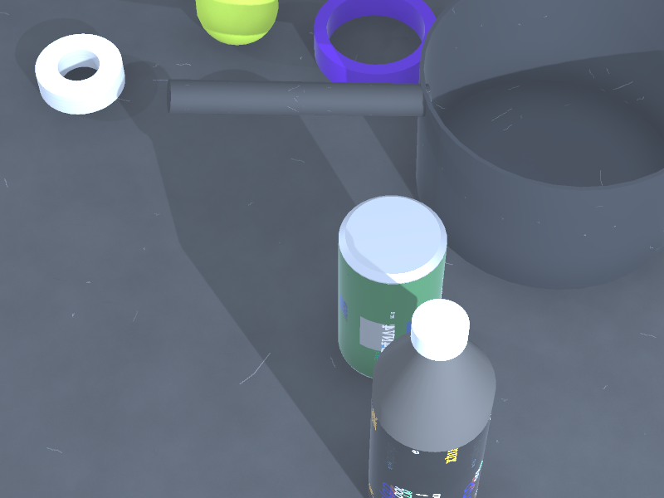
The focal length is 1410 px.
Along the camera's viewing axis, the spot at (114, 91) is 107.2 centimetres out.
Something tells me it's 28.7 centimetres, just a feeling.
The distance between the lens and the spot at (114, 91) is 107.2 centimetres.
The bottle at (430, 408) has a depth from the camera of 75.1 centimetres.
